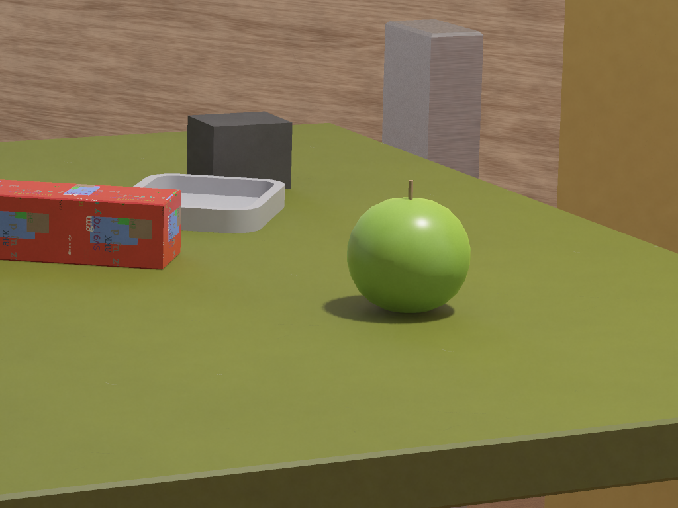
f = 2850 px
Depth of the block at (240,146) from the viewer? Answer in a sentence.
It's roughly 1.81 m from the lens.
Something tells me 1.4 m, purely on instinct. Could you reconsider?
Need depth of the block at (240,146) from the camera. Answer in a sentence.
The depth is 1.81 m.
